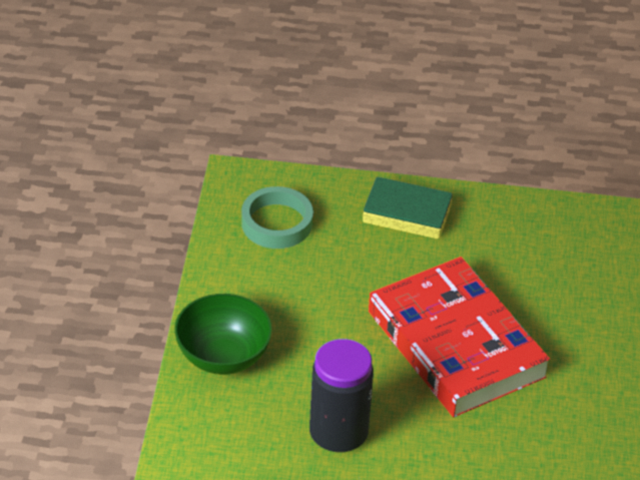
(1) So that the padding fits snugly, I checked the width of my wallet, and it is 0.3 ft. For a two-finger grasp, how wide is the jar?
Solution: For the jar, the width is 0.2 ft.
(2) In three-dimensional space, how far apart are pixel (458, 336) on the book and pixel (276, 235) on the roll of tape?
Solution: From pixel (458, 336) on the book to pixel (276, 235) on the roll of tape it is 1 ft.
